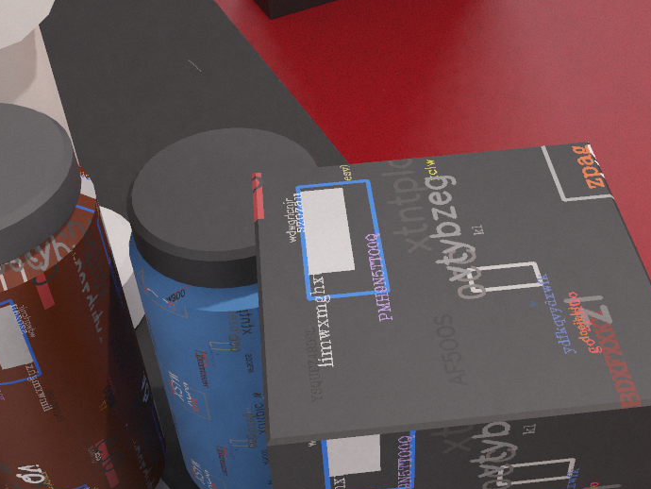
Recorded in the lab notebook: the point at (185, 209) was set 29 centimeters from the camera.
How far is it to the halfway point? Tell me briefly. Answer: That comes to 14.5 centimeters.
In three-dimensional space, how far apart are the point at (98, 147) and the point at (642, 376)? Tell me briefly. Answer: 41.8 centimeters
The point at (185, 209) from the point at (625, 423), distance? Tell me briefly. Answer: 16.2 centimeters
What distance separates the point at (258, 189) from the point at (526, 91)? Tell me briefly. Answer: It comes to 152.5 centimeters.
